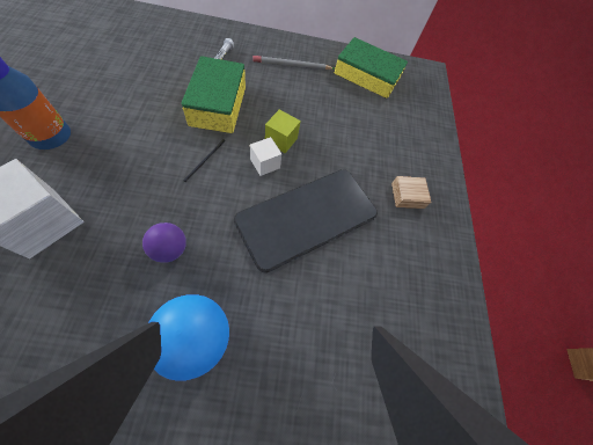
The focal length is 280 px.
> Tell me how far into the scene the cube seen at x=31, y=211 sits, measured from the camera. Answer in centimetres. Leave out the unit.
25
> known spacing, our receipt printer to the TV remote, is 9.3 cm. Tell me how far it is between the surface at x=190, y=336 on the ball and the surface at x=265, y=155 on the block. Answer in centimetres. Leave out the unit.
21
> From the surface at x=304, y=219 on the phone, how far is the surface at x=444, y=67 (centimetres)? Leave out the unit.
40.6
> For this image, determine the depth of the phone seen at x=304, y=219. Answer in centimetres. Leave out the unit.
32.8
